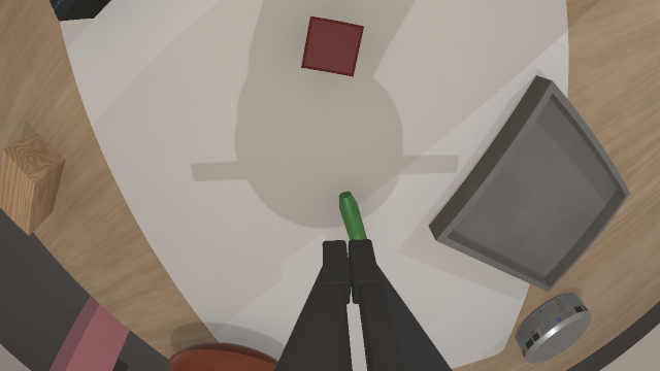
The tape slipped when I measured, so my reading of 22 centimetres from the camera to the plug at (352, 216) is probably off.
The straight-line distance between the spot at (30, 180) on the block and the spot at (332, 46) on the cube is 18 centimetres.
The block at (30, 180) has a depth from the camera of 12 centimetres.
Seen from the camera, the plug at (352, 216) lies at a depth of 16 centimetres.
